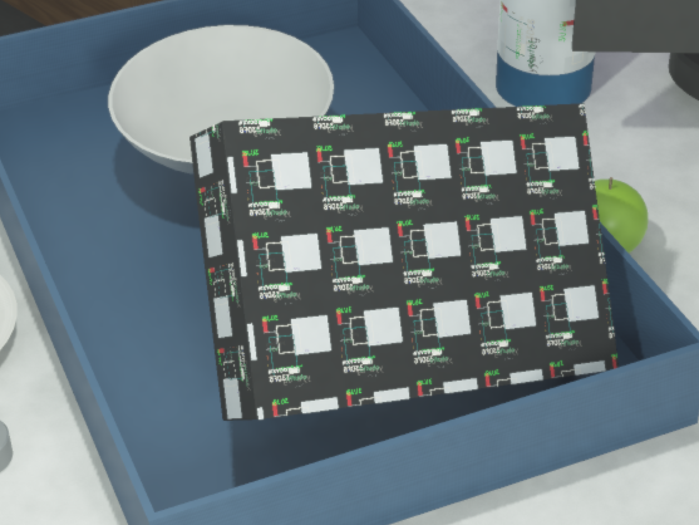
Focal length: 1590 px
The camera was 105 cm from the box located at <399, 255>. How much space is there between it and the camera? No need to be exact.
105 cm.

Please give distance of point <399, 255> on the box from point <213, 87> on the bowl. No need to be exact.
37 cm.

